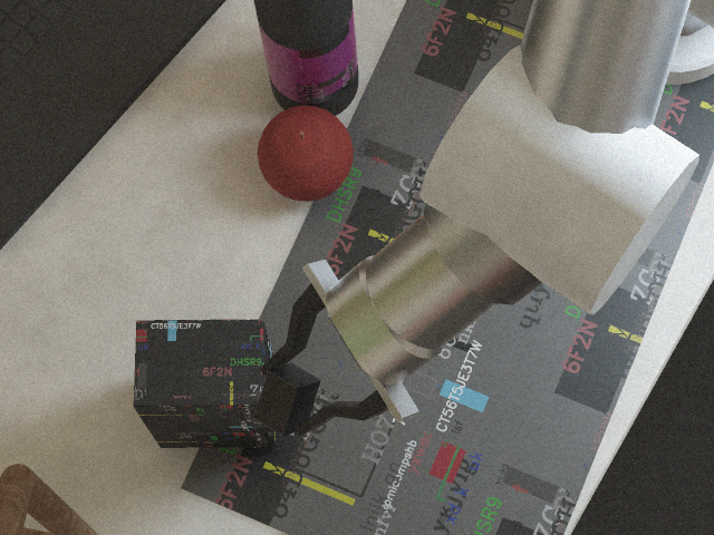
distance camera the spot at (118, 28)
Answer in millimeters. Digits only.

1630

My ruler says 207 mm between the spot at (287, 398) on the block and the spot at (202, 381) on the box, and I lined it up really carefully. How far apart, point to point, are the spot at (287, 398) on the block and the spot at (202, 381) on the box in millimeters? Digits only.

207

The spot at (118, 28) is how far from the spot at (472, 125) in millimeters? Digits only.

698

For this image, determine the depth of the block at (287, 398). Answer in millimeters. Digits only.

1274

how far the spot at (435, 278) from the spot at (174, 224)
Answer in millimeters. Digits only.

558

